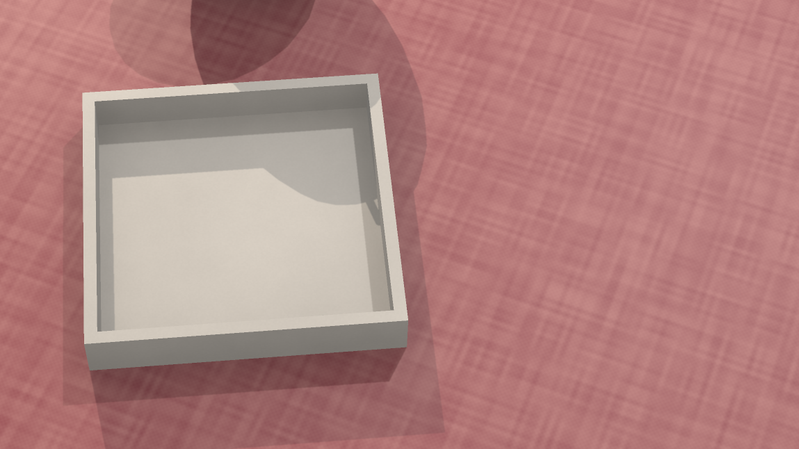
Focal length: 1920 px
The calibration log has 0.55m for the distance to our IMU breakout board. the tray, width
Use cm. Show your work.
Depth ≈ 62.9 cm
Edge pixels: (83, 231), (393, 209)
Size in pixels = √((393 − 83)² + (231 − 209)²) = 311 px
Real size = depth × size in pixels ÷ focal length = 62.9 × 311 ÷ 1920 = 10.2 cm
